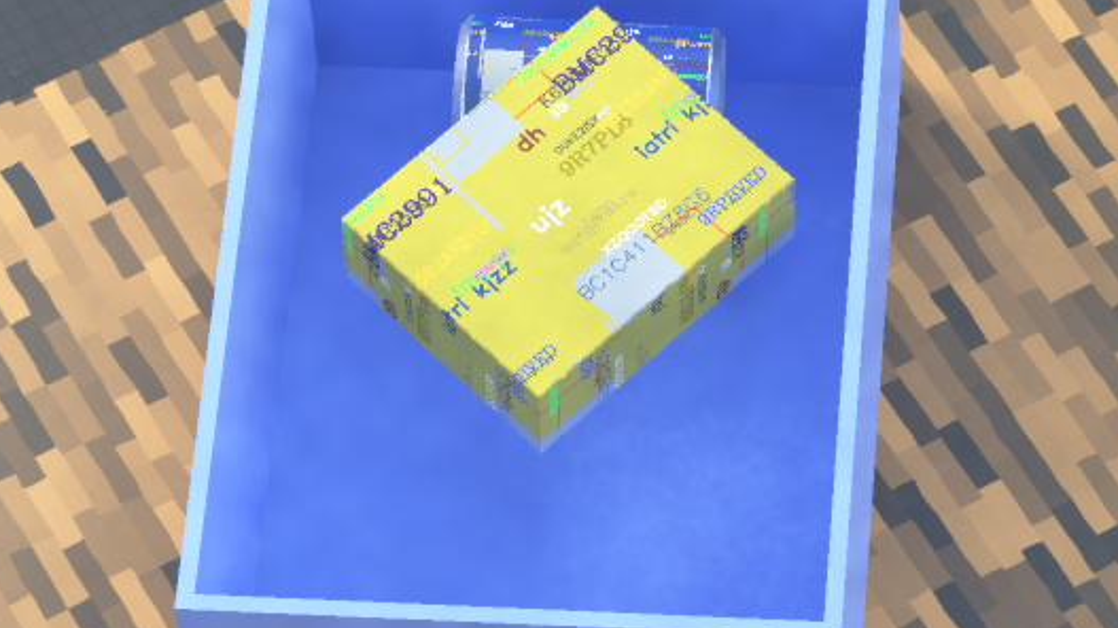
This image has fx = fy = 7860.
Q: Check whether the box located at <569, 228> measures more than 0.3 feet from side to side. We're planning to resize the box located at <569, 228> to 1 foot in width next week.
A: Yep.
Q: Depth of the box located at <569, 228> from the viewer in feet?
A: 10.4 feet.
